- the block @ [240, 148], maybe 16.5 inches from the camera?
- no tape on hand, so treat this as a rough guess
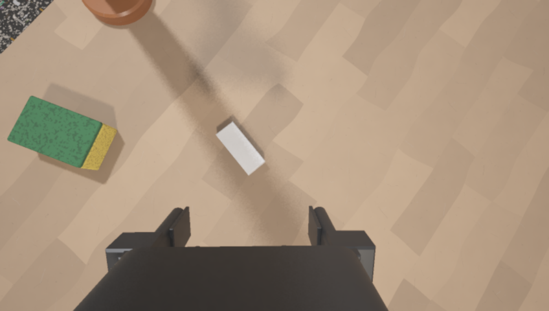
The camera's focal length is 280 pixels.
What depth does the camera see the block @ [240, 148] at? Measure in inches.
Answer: 13.6
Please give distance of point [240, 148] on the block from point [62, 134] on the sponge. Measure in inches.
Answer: 8
